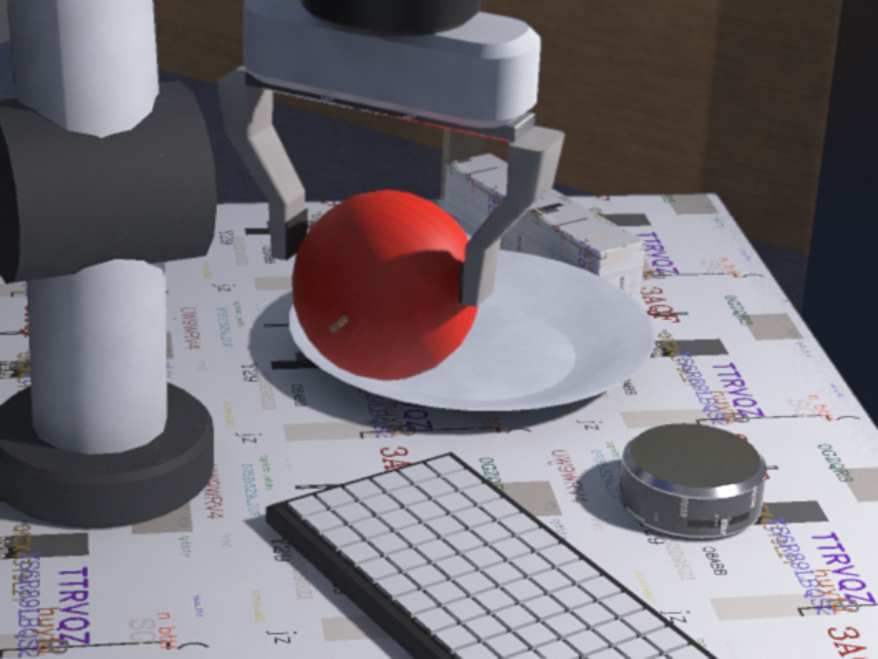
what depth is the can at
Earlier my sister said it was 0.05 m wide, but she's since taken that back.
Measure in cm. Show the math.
True span ≈ 8.3 cm
Opposite edges: (620, 473), (763, 489)
Span in the image = √((763 - 620)² + (489 - 473)²) = 144 px
Focal length ≈ 2200 px
Depth = focal length × true span / span in the image = 2200 × 8.3 / 144 = 126.8 cm
